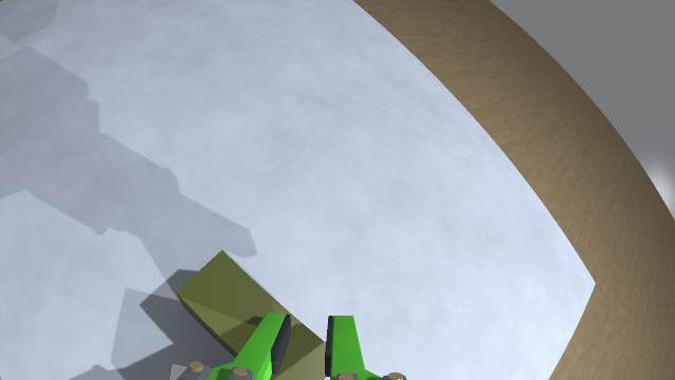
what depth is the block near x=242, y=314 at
152 millimetres

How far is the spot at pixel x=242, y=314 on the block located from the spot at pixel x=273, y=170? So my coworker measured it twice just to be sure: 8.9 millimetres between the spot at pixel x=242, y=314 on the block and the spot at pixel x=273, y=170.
It looks closer to 127 millimetres, so I'd double-check that 8.9 millimetres.

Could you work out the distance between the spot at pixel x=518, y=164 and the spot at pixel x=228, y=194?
1796 millimetres

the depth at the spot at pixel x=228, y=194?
230 millimetres

